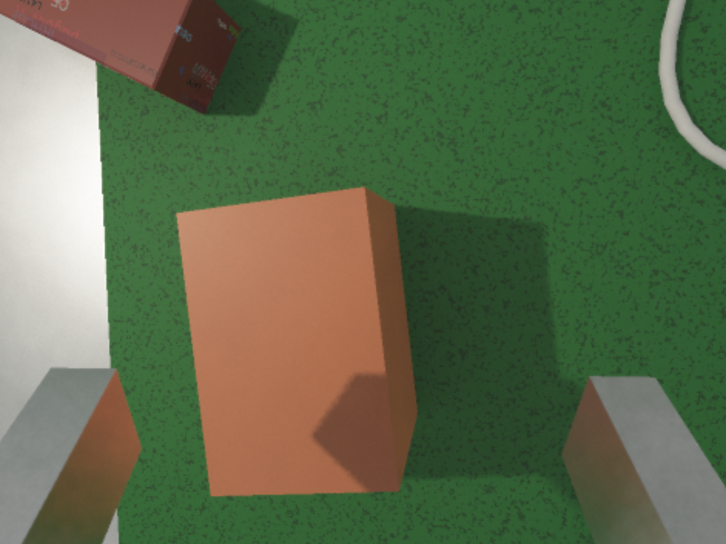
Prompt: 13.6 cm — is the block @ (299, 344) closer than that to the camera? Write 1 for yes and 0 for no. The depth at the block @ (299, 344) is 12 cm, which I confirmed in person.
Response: 1

